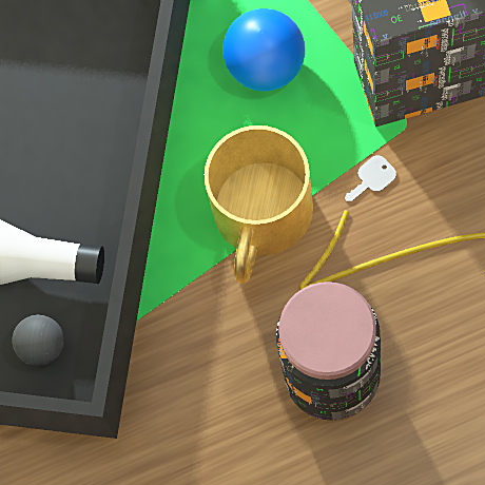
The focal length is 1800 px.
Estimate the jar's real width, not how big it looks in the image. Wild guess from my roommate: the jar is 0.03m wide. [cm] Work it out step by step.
Distance ≈ 129.7 cm
Edge pixels: (278, 351), (380, 351)
Span in pixels = 380 − 278 = 102 px
True span = distance × span in pixels / focal length = 129.7 × 102 / 1800 = 7.3 cm
